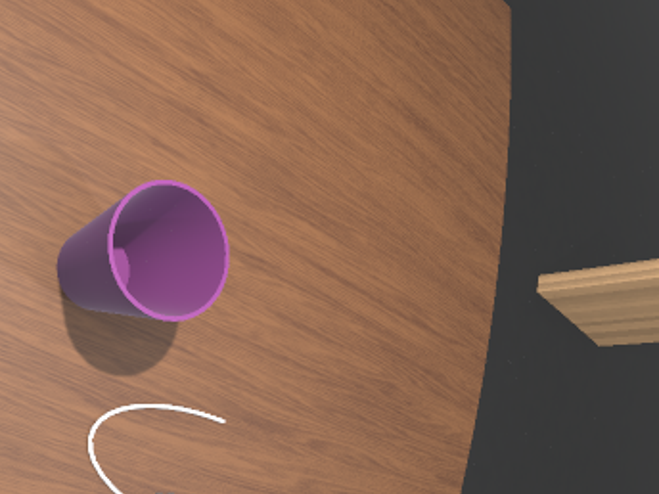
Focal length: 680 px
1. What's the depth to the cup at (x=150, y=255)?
Approximately 47.7 centimeters
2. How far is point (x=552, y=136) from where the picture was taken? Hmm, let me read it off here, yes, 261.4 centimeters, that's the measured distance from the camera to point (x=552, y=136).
261.4 centimeters
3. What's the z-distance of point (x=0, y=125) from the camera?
Approximately 43.7 centimeters
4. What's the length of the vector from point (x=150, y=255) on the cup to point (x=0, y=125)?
Approximately 14.5 centimeters
